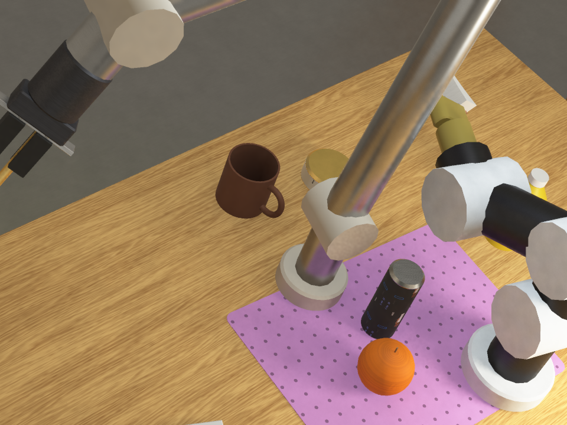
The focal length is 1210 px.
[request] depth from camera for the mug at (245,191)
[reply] approx. 1.81 m
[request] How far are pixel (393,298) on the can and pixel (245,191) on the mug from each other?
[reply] approx. 0.28 m
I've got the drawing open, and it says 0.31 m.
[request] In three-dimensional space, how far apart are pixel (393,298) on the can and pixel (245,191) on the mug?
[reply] 0.31 m
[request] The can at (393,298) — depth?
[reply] approx. 1.86 m
